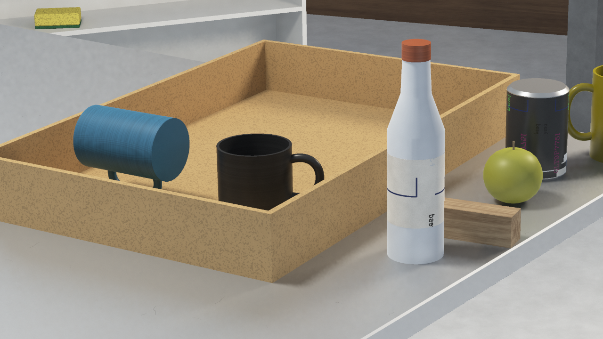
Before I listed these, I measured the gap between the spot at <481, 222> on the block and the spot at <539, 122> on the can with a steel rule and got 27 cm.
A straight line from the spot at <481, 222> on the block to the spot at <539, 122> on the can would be 27 cm long.
